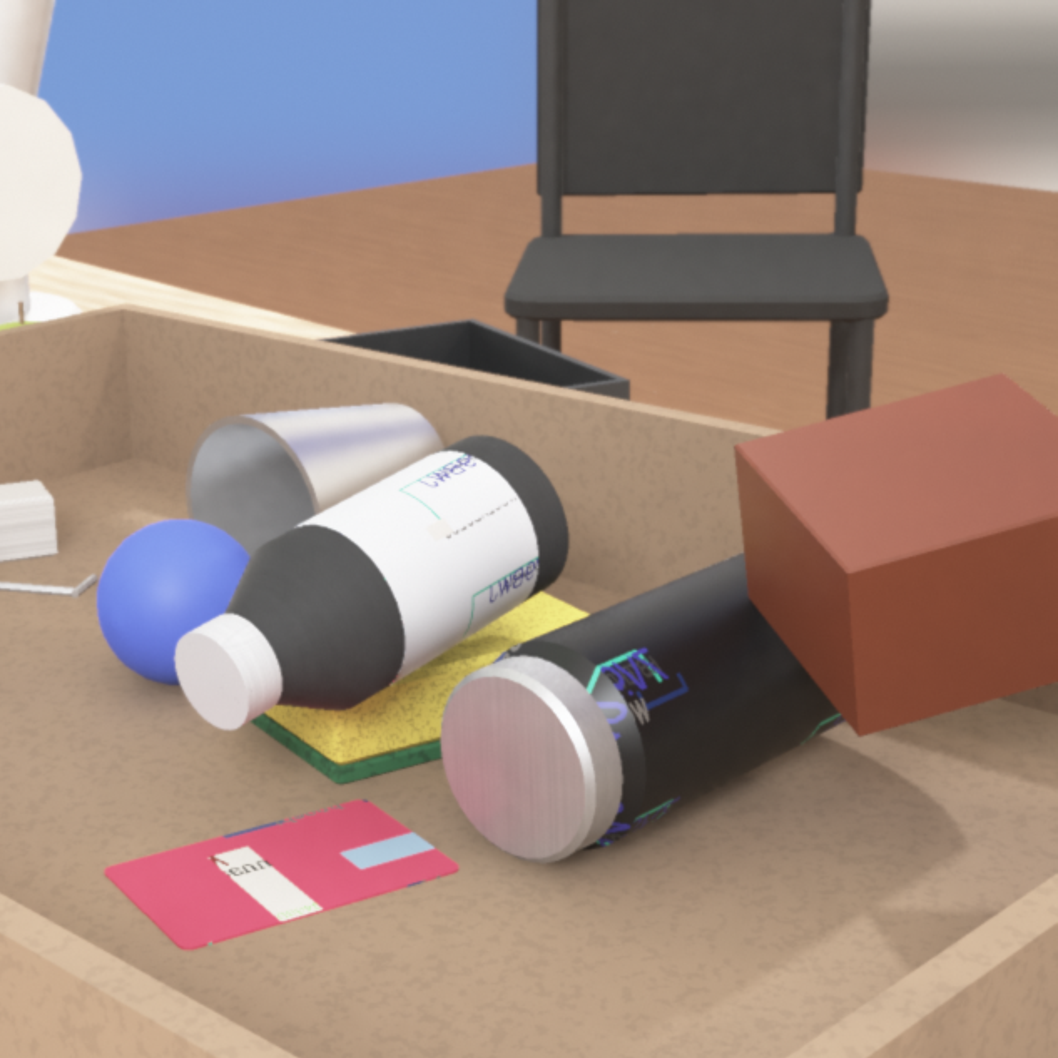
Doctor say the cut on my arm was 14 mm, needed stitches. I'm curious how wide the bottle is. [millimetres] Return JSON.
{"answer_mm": 52}
